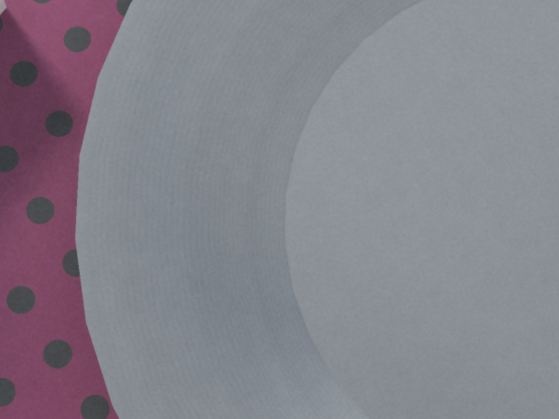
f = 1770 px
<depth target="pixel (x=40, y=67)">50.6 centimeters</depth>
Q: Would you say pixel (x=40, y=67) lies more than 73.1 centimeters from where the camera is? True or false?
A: false
